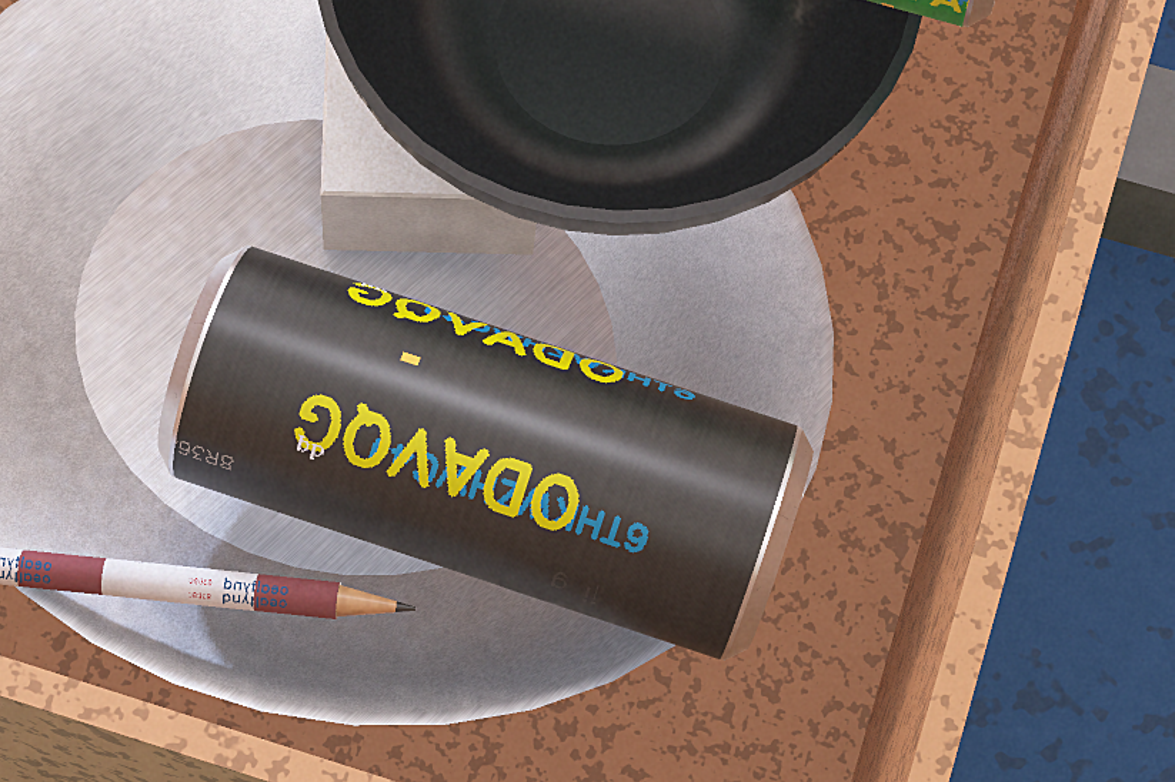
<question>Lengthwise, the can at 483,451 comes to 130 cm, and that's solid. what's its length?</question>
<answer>I think there's been a mix-up: it looks like 133 mm, not 130 cm.</answer>
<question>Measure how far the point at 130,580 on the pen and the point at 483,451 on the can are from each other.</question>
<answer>80 mm</answer>
